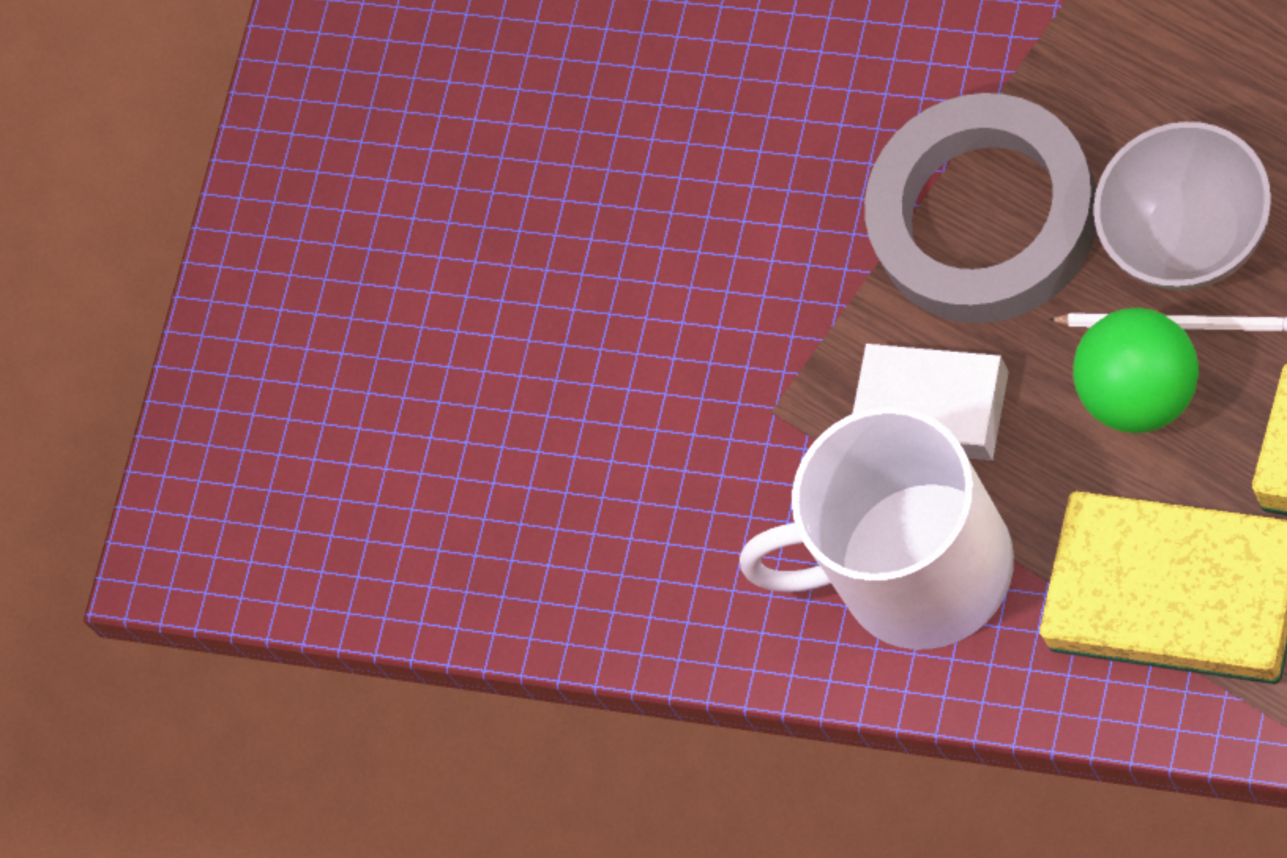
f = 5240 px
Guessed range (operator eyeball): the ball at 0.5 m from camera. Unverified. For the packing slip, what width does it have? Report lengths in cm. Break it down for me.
Distance ≈ 250.0 cm
Endpoints: (1074, 370), (1197, 370)
Size in the image = 1197 - 1074 = 123 px
True size = distance × size in the image / focal length = 250.0 × 123 / 5240 = 5.9 cm
